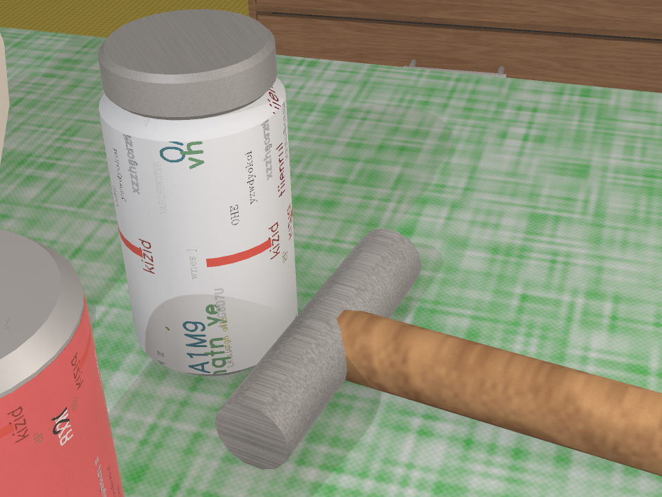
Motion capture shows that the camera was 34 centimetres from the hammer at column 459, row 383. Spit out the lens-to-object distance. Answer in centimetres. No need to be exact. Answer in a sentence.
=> The camera is 34 centimetres from the hammer at column 459, row 383.
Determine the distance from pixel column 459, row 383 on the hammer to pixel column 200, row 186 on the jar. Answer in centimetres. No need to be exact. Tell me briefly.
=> 10 centimetres
